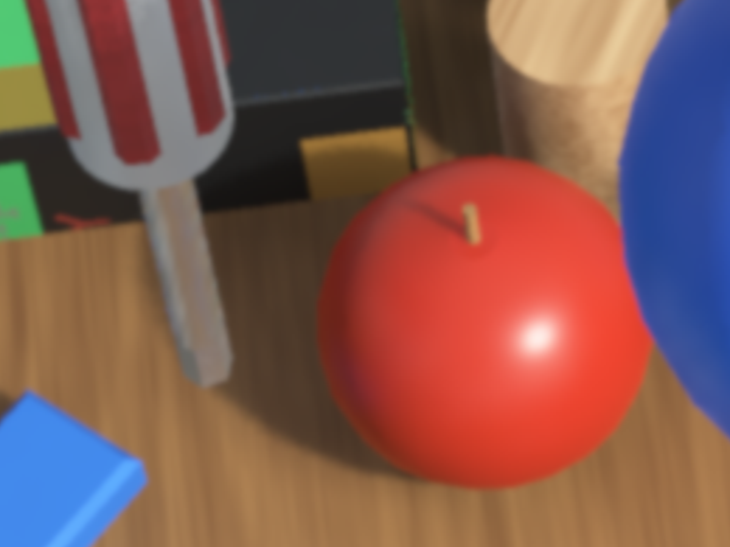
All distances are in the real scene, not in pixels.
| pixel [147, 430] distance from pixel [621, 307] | 11 cm. |
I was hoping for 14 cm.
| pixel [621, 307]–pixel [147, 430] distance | 11 cm. |
